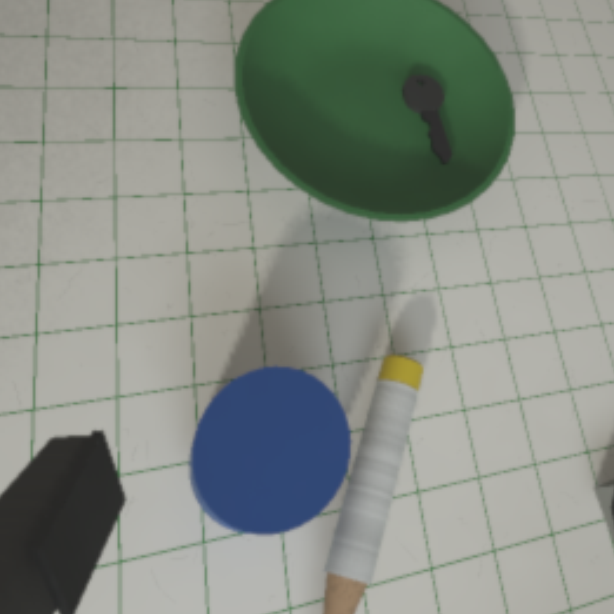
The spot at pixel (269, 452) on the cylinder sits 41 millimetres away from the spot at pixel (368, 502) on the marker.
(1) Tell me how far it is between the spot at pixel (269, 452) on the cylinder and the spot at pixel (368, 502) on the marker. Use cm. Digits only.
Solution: 4.1
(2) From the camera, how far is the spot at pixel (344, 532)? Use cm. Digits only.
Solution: 22.3
